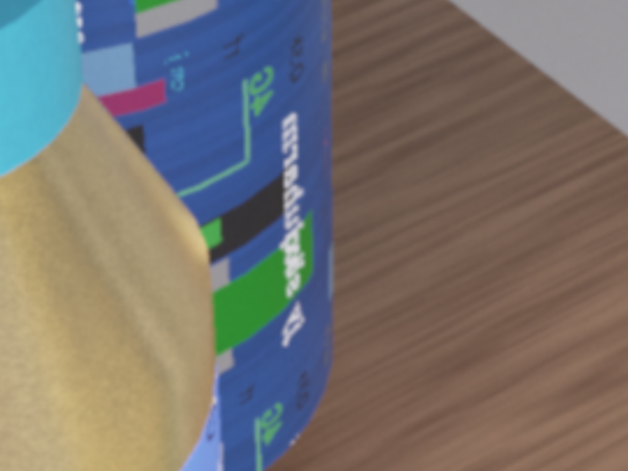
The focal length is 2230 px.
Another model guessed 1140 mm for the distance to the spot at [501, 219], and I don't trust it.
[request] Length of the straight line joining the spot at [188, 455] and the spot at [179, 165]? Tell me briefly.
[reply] It's about 51 mm.
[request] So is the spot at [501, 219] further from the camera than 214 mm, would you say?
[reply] yep
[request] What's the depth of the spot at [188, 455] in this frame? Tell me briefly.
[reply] It's about 195 mm away.
